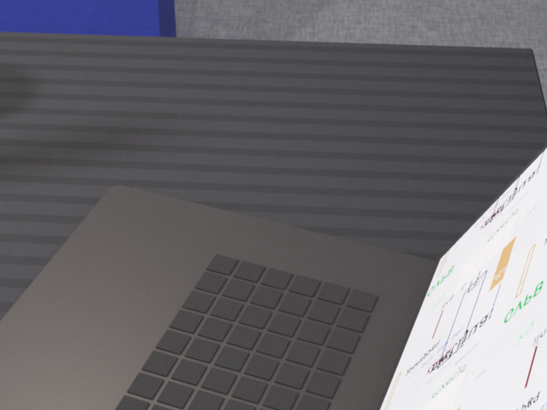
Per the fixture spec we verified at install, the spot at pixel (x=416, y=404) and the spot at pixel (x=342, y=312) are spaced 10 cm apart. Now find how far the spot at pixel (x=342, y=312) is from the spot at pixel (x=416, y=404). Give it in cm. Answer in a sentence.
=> It comes to 10 cm.
